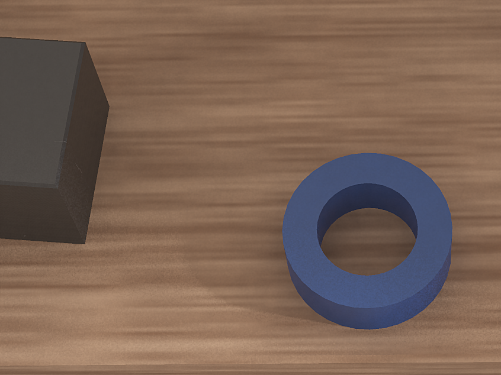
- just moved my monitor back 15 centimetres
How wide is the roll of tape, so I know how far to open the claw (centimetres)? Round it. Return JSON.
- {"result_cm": 5}
